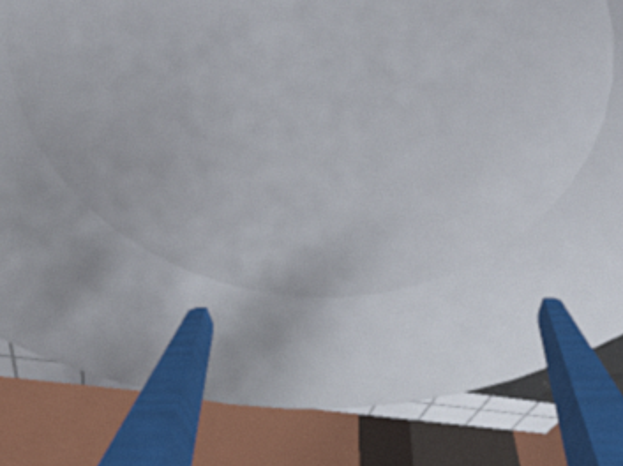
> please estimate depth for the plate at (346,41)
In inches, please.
Roughly 5.4 in from the viewpoint.
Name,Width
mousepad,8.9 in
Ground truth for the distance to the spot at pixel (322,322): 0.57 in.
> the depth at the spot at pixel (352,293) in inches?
Maybe 8.3 in.
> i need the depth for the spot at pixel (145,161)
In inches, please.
Around 6.7 in.
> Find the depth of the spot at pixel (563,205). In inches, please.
Maybe 6.8 in.
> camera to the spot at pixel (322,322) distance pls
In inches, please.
0.57 in can't be right. It looks like about 8.7 in.
